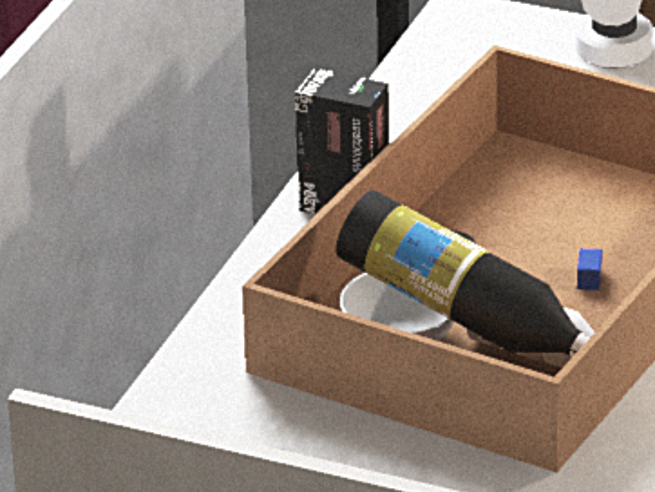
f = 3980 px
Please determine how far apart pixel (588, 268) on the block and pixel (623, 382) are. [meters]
0.21

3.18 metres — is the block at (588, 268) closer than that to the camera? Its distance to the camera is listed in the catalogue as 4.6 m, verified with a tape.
no

